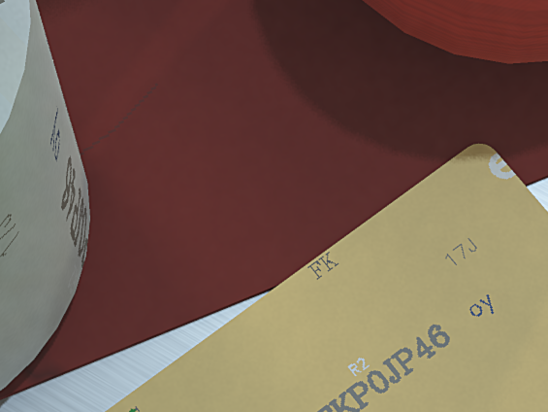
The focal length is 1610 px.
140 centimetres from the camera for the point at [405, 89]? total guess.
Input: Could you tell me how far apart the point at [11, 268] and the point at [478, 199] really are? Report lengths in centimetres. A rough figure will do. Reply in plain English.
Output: My estimate is 9 centimetres.
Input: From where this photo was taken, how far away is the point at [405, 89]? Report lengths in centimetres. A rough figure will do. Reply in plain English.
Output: Around 28 centimetres.
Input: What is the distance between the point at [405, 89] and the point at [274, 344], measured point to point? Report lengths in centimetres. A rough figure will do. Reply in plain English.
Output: 5 centimetres or so.
